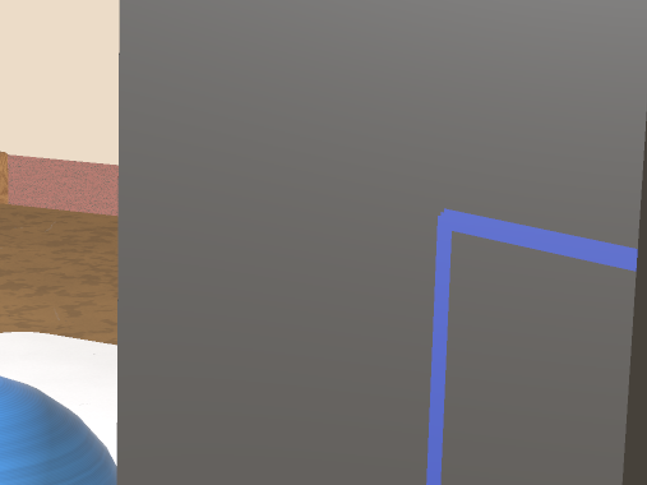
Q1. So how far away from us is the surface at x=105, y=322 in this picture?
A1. approx. 27.2 in

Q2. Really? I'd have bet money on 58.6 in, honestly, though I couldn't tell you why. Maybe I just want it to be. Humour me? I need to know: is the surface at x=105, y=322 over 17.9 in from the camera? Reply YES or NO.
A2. YES

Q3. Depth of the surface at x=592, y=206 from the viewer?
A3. approx. 5.6 in

